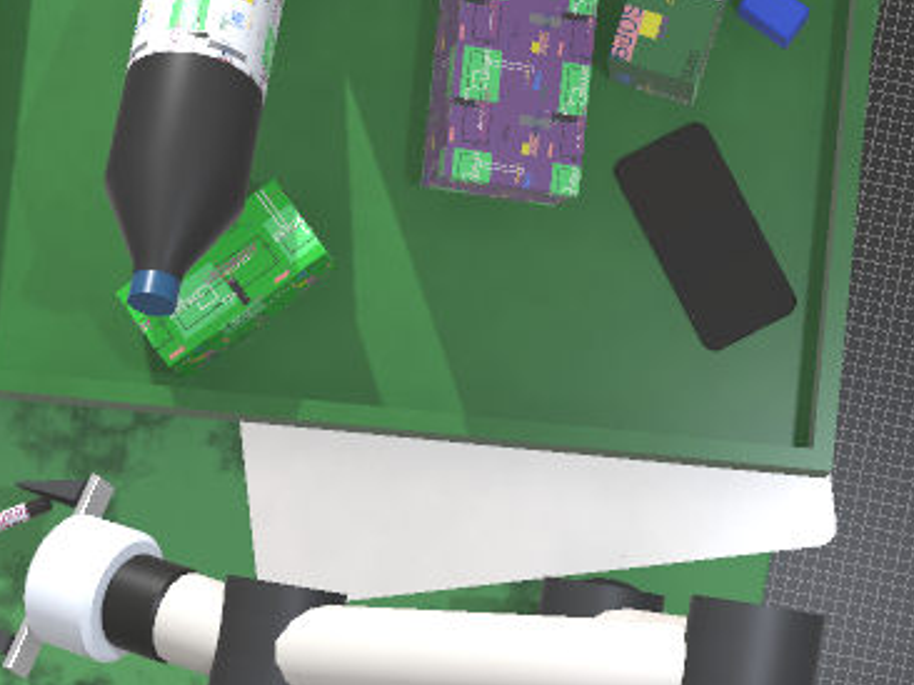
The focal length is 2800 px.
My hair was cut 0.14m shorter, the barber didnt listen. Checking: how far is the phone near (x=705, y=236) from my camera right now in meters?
roughly 1.87m
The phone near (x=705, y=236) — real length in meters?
roughly 0.14m
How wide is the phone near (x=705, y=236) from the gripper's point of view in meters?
roughly 0.07m
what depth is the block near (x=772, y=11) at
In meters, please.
roughly 1.85m
